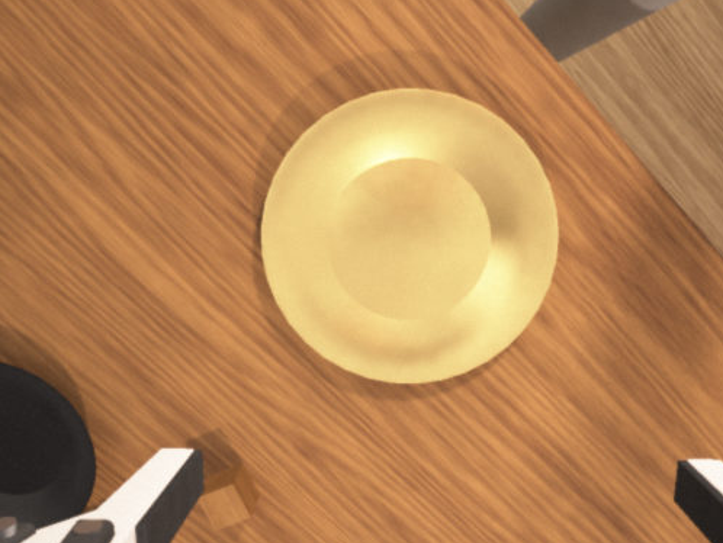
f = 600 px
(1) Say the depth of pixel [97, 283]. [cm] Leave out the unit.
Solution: 45.9
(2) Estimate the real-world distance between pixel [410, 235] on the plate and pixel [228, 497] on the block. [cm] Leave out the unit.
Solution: 24.2
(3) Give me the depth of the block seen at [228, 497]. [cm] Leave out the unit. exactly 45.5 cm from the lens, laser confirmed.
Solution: 45.5
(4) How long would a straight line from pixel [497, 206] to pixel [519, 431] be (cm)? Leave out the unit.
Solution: 18.1
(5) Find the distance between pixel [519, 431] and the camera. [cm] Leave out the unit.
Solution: 46.6
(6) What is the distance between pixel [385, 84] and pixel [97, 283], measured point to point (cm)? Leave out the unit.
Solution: 25.9
